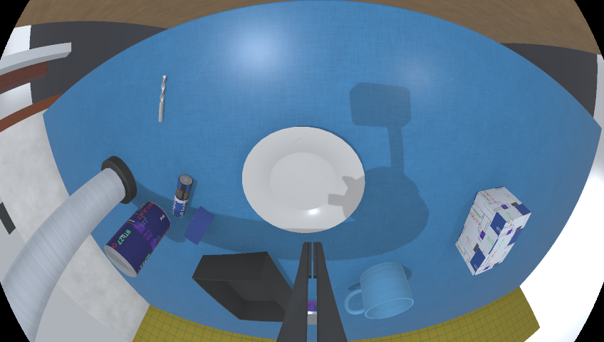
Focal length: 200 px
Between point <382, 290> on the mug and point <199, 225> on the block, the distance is 29.5 centimetres.
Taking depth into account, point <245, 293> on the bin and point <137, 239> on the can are 26.9 centimetres apart.
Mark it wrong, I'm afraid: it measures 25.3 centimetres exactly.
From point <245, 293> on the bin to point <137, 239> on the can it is 25.3 centimetres.
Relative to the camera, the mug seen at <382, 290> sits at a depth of 24.4 centimetres.
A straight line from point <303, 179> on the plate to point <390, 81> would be 13.7 centimetres long.
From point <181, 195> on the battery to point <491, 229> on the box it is 41.7 centimetres.
